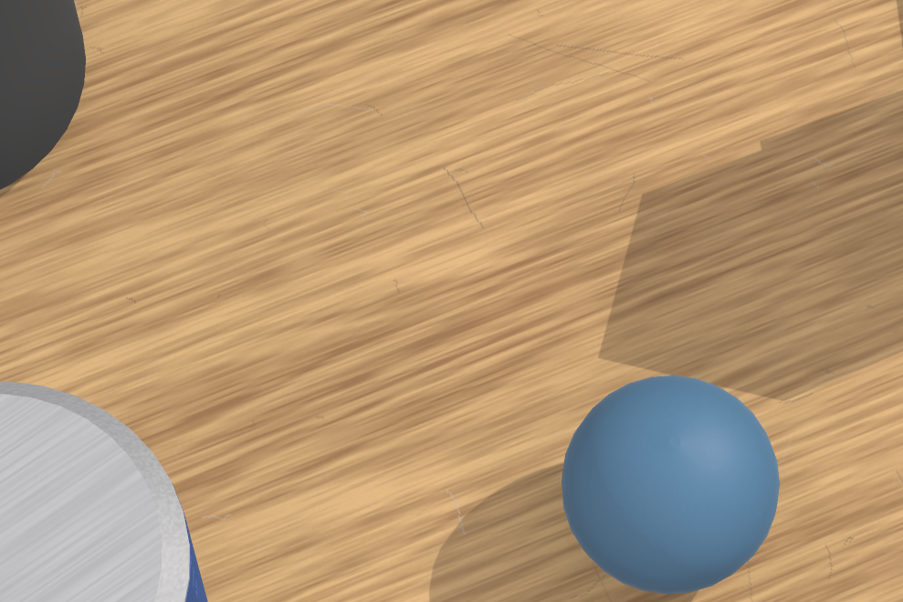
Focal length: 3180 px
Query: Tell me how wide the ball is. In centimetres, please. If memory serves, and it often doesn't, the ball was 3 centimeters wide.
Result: 4.2 centimetres
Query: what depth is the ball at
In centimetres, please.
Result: 60.3 centimetres
